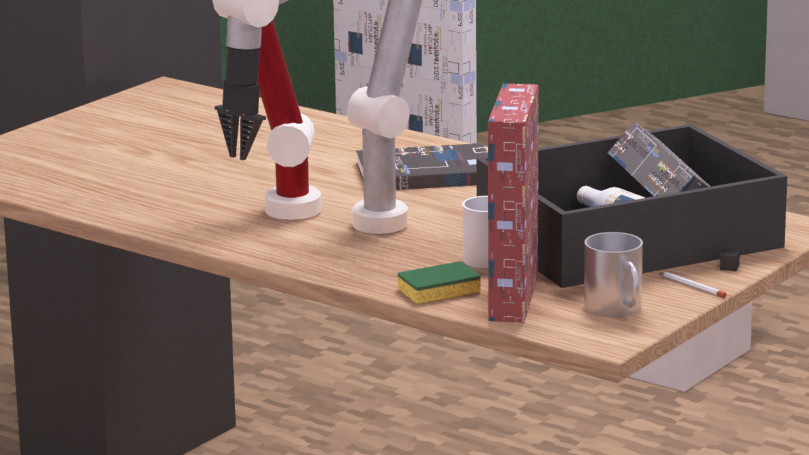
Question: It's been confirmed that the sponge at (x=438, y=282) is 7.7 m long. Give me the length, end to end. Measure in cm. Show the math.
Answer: 7.7 m can't be right, so I'll go by the picture.
Distance from the camera ≈ 397.0 cm
Edge pixels: (399, 290), (479, 275)
Size in pixels = √((479 − 399)² + (290 − 275)²) = 81 px
Focal length ≈ 2600 px
Actual size = distance from the camera × size in pixels / focal length = 397.0 × 81 / 2600 = 12.4 cm
